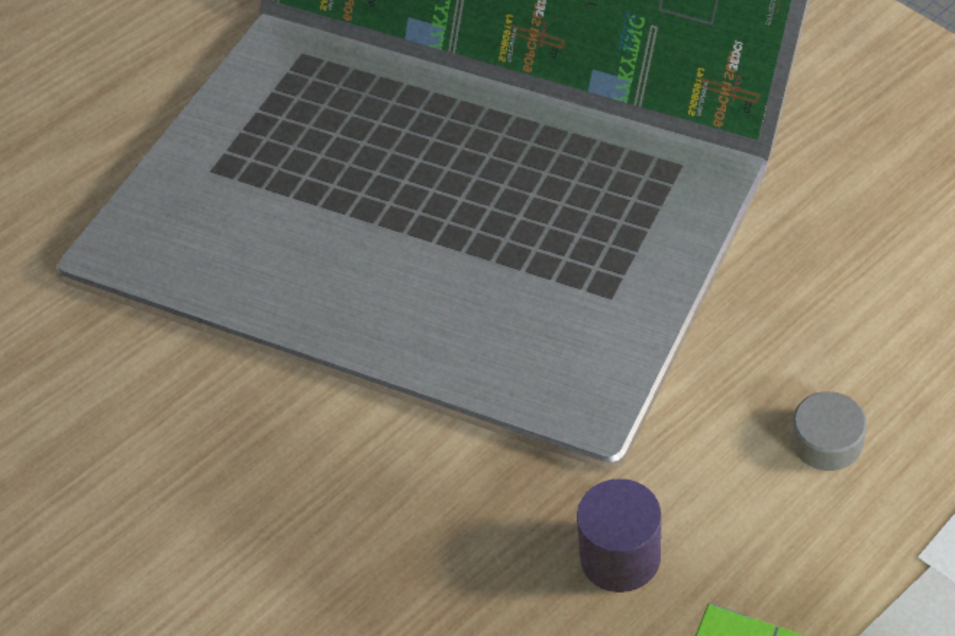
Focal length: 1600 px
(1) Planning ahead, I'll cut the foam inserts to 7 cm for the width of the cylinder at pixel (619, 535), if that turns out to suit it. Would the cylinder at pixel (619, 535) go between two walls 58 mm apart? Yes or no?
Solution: Yes
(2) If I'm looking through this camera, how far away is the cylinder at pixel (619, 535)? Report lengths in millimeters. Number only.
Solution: 776
